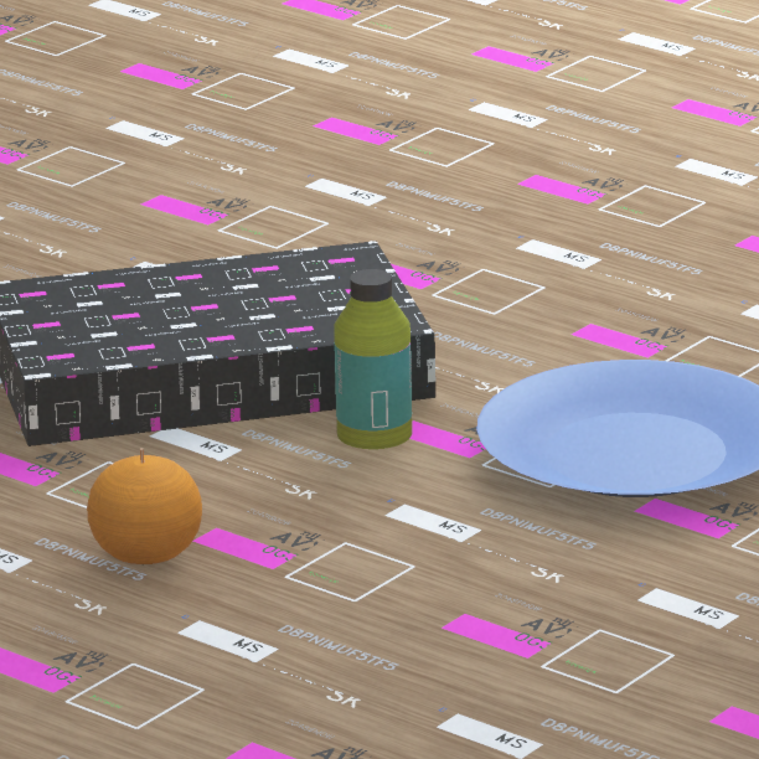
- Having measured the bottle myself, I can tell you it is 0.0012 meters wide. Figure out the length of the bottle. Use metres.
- My estimate is 0.13 meters.
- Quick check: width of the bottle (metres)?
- About 0.05 meters, going by the photo. Is 0.0012 meters a typo?
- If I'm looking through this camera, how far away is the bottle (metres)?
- The camera is 3.22 meters from the bottle.
